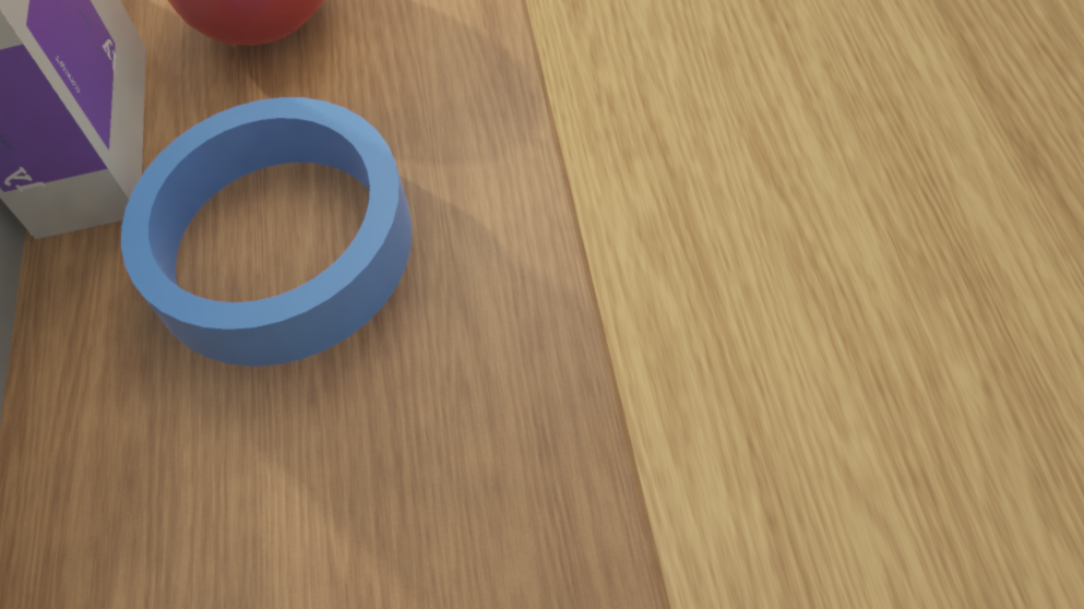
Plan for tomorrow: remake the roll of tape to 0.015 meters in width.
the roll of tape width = 0.092 meters
